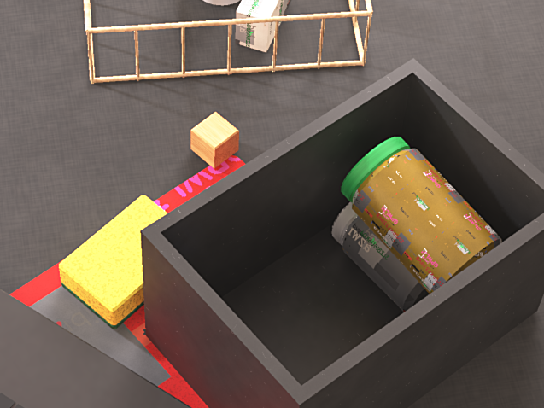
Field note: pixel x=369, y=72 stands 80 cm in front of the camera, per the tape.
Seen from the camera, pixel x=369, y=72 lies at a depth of 80 cm.
